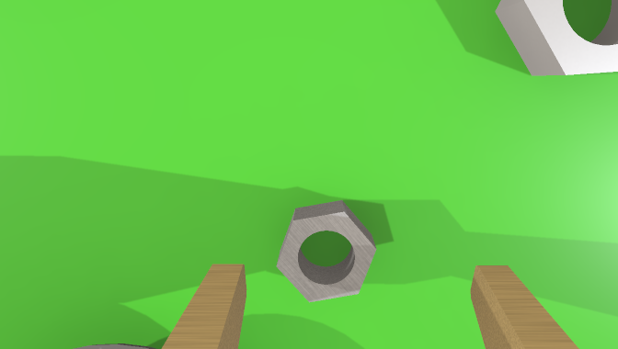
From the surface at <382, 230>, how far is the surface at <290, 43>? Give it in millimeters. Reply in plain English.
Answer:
From the surface at <382, 230> to the surface at <290, 43> it is 64 mm.
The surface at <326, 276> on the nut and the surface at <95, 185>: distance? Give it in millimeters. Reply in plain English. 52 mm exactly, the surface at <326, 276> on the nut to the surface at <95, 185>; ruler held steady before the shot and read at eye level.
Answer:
A string stretched from the surface at <326, 276> on the nut to the surface at <95, 185> would measure 52 mm.
